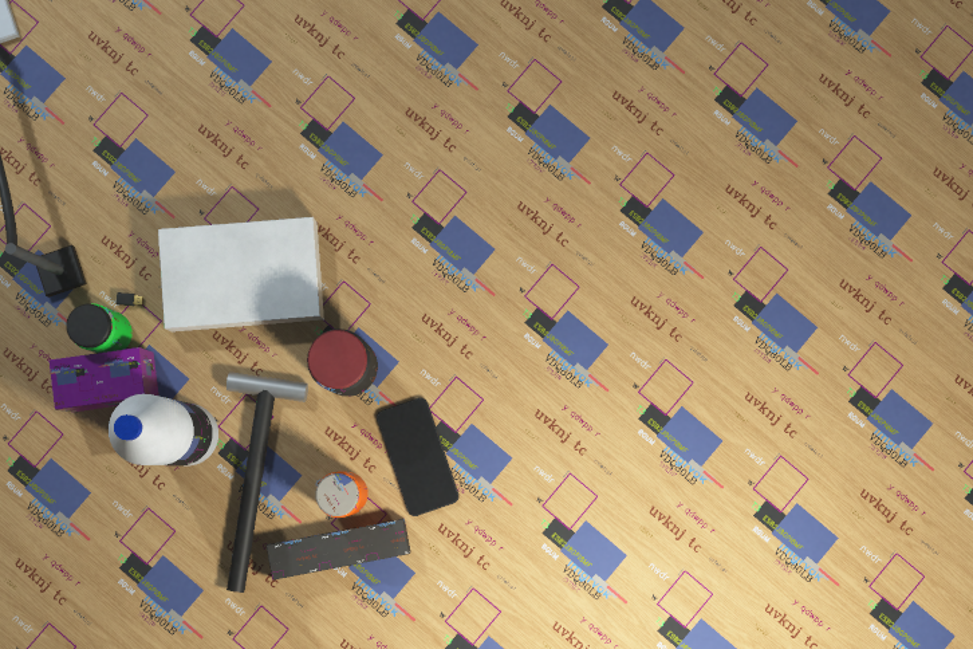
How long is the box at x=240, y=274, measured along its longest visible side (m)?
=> Estimated 0.22 m.
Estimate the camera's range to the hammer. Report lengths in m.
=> About 1.88 m from the camera.
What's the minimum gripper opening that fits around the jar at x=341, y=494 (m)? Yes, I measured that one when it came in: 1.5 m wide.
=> It looks closer to 0.07 m, so I'd double-check that 1.5 m.
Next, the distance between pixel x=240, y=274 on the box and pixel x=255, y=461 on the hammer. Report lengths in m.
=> Somewhere around 0.26 m.
